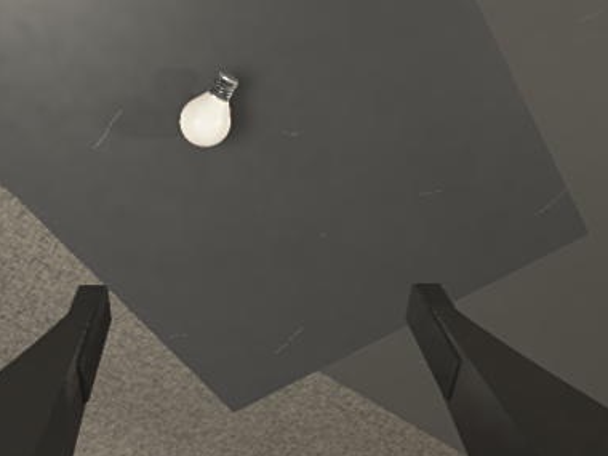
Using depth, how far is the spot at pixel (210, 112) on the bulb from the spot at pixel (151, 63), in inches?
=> 2.5 inches
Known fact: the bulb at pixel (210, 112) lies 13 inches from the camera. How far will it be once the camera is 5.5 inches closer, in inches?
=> 7.5 inches
